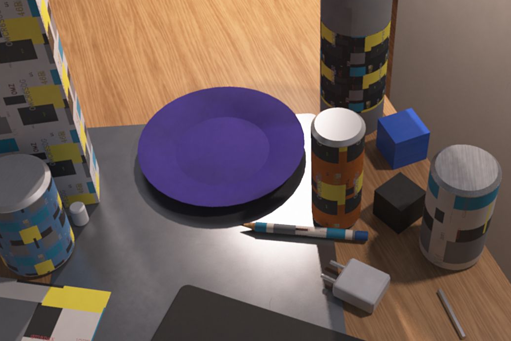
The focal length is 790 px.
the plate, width Approximately 190 millimetres.
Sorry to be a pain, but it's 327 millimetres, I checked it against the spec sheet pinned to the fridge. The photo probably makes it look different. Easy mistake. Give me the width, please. 327 millimetres.
